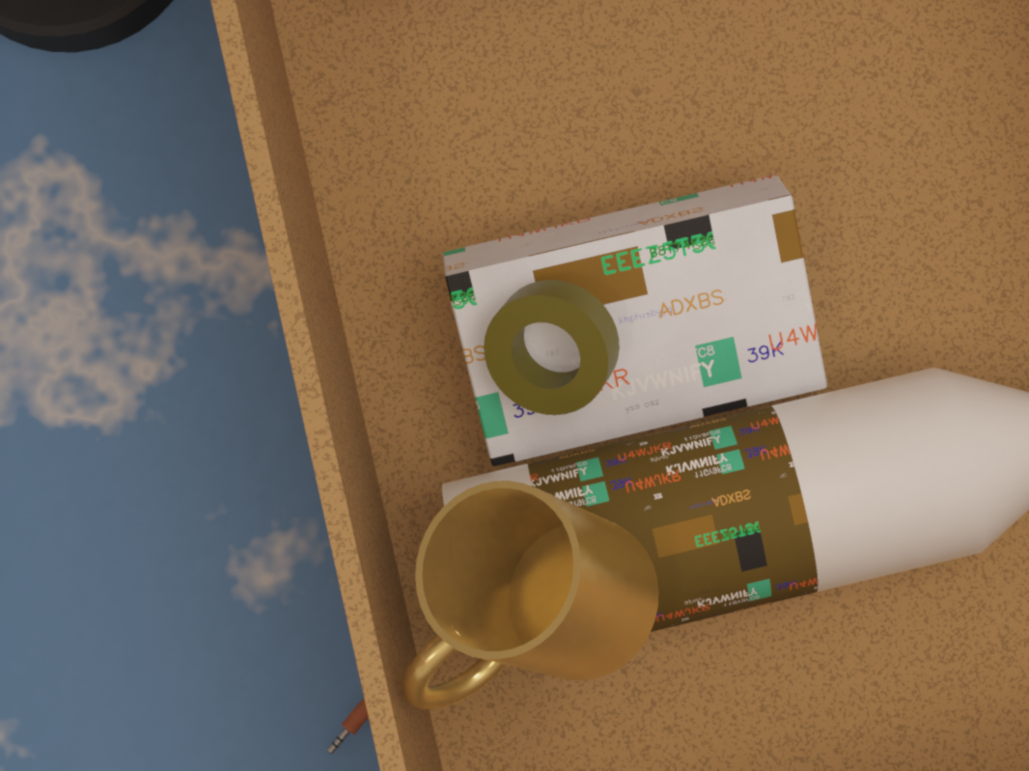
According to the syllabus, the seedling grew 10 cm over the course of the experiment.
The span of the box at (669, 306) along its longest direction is 16 cm.
